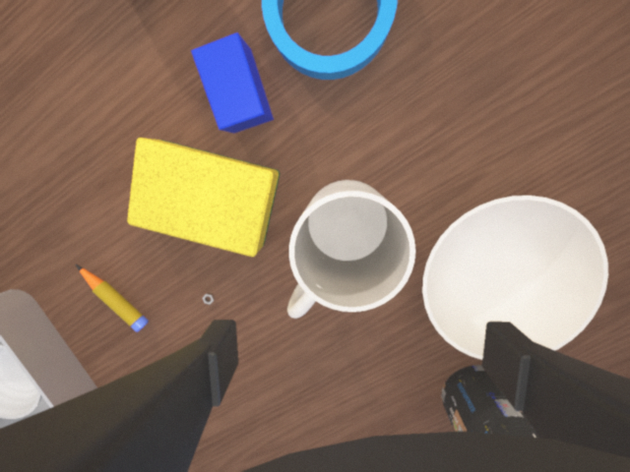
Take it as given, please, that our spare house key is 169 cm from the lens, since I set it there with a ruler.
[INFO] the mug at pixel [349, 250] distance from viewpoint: 30 cm
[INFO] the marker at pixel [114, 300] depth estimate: 32 cm
